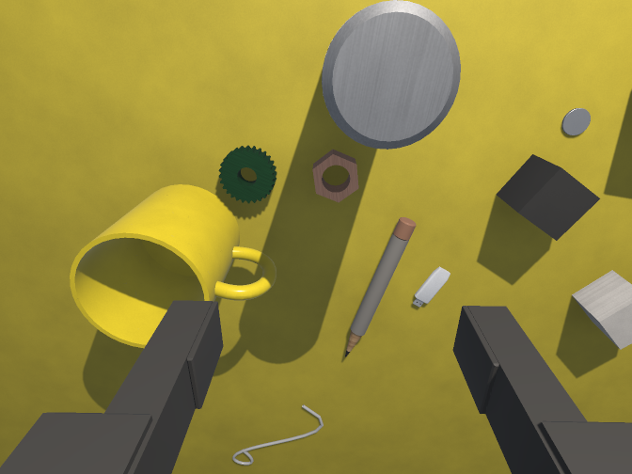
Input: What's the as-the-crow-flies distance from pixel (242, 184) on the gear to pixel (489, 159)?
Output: Approximately 19 centimeters.
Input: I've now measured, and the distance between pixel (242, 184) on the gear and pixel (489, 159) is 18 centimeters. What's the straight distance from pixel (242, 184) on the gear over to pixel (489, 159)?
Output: 18 centimeters.
